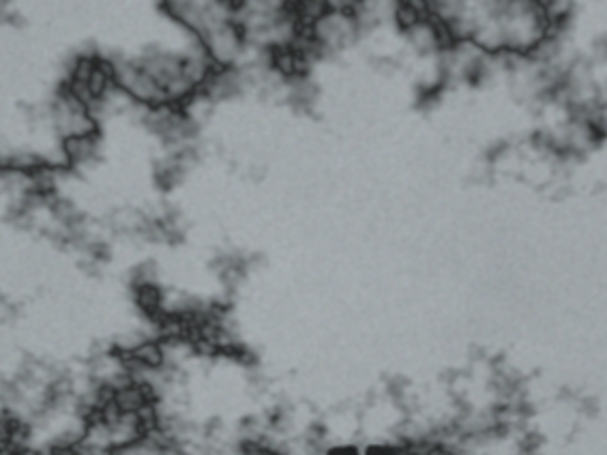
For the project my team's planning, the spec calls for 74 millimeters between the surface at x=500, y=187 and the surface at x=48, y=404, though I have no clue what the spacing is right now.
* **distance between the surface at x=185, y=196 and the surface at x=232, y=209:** 8 millimeters
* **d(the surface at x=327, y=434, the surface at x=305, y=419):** 5 millimeters
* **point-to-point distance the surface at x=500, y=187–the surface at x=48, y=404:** 88 millimeters
